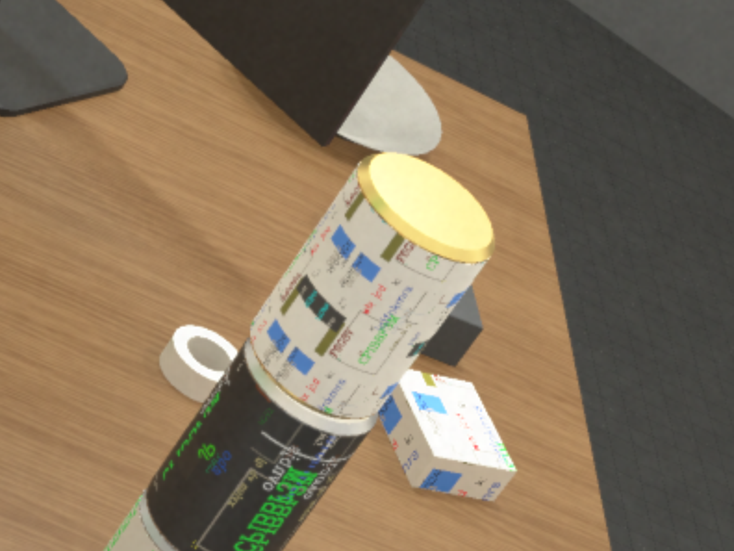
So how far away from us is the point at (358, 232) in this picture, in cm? Depth: 110.8 centimeters.
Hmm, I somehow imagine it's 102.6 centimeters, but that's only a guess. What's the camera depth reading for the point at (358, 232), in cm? Roughly 110.8 centimeters.
